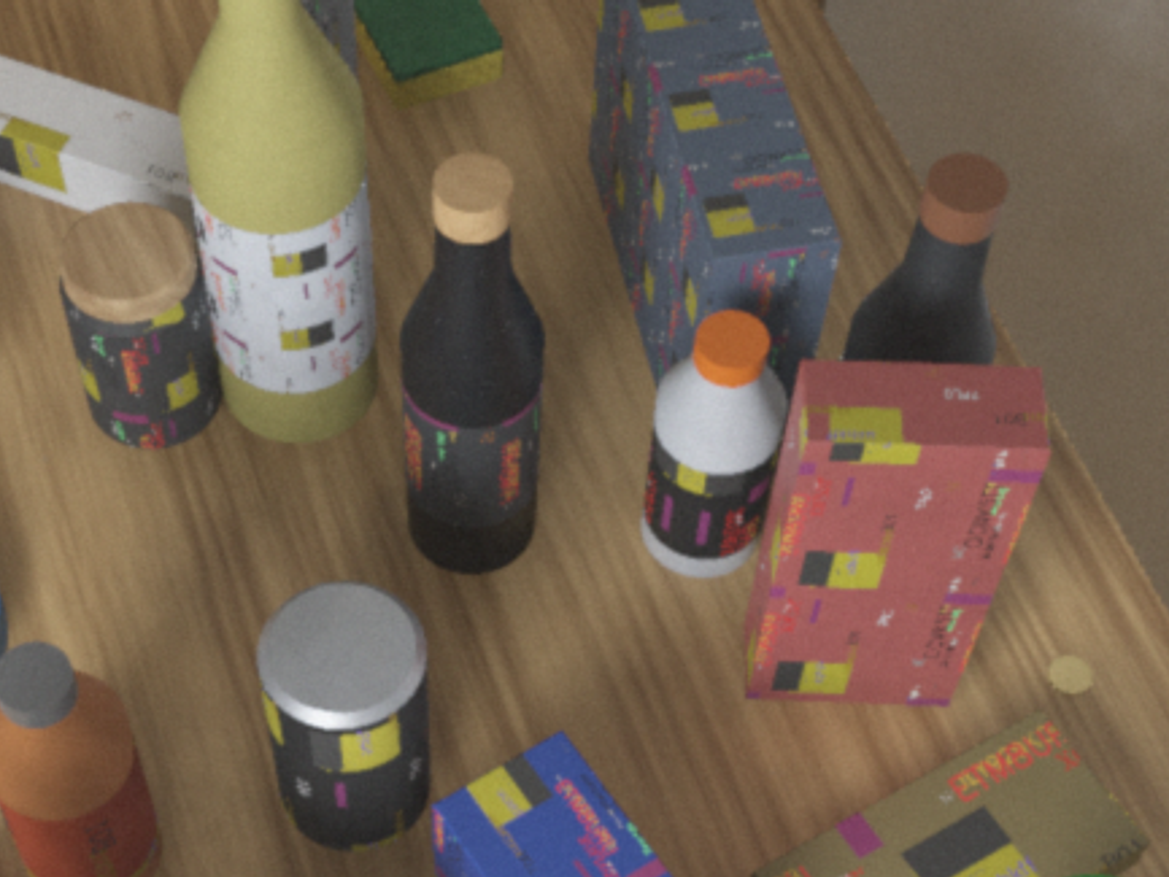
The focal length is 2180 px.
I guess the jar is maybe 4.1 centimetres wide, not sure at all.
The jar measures 6.1 centimetres across.
